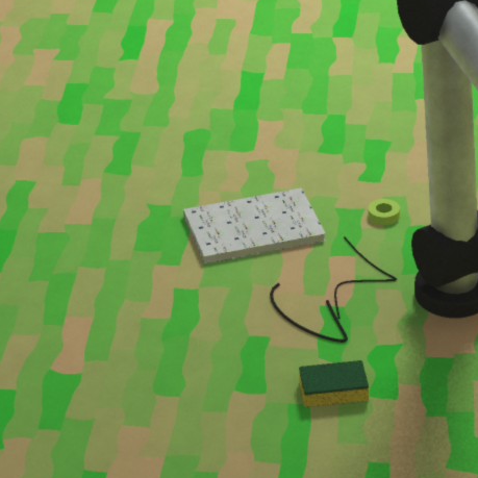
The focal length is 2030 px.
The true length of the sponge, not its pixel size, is 0.11 m.
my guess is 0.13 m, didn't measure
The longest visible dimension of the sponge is 0.11 m.
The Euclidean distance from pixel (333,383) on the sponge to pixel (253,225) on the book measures 0.51 m.
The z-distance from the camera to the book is 3.86 m.
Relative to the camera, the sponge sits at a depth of 3.45 m.
